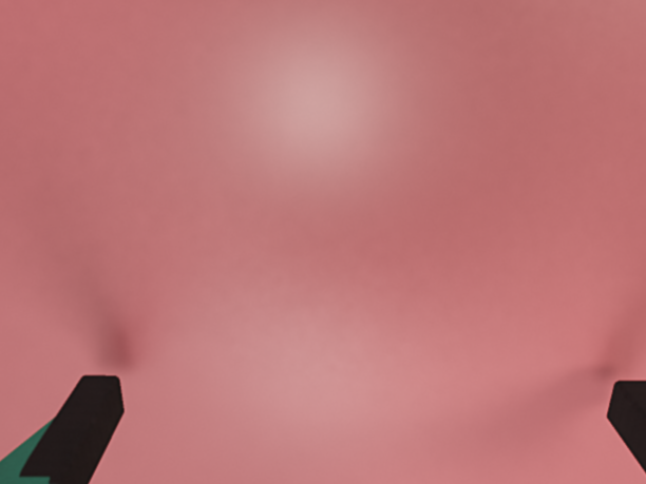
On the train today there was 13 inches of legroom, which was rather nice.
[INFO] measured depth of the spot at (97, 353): 5.1 inches
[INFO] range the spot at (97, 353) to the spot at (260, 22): 3.1 inches
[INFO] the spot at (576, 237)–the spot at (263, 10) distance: 3 inches
